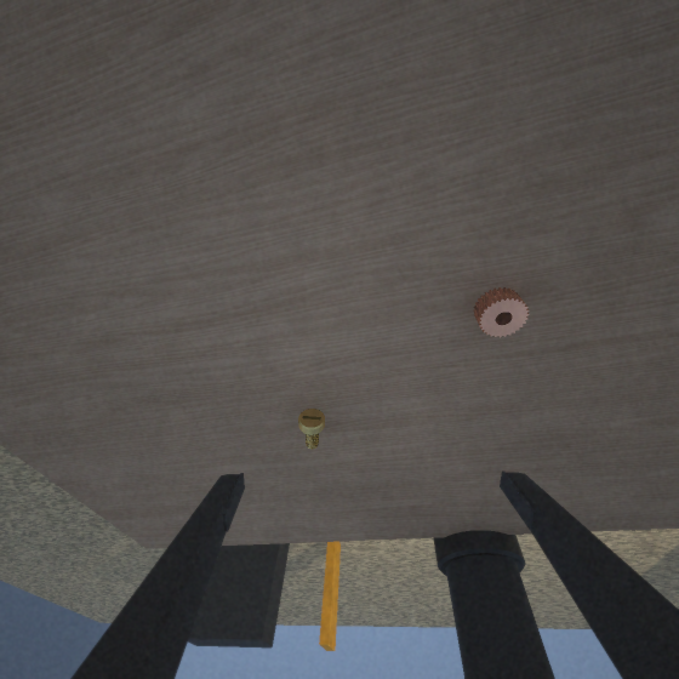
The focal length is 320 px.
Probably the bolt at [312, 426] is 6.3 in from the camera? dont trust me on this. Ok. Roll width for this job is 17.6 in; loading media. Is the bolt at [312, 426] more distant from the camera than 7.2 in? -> yes
